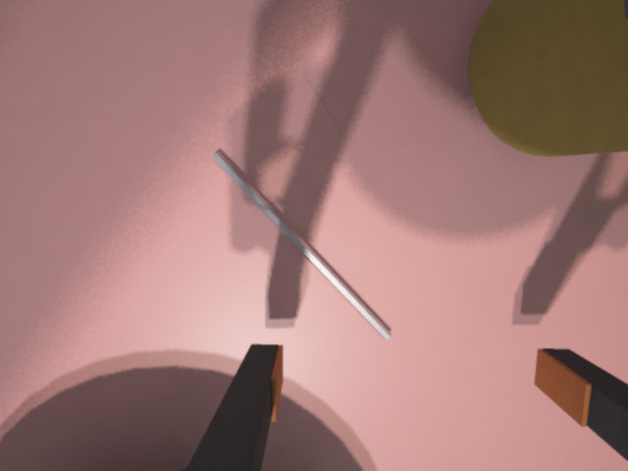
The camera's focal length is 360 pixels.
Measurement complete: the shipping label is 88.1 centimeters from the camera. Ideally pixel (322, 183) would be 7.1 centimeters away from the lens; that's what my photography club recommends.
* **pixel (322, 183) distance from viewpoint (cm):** 11.1
